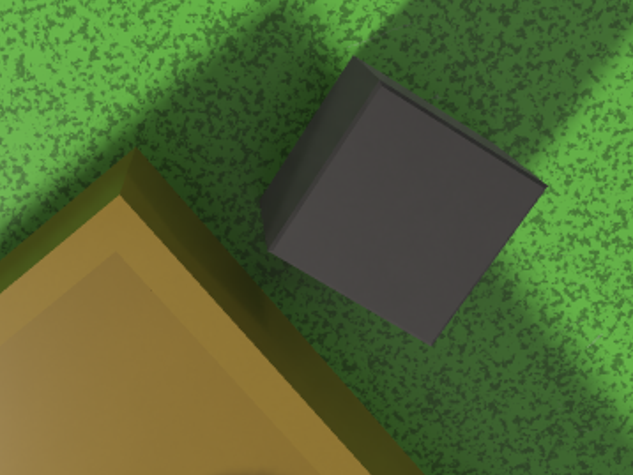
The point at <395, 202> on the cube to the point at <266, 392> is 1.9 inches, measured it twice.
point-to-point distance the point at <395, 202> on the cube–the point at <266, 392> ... 1.9 inches.
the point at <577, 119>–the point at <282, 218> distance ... 3.2 inches.
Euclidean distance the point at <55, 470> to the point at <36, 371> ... 1.1 inches.
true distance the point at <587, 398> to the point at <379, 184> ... 4 inches.
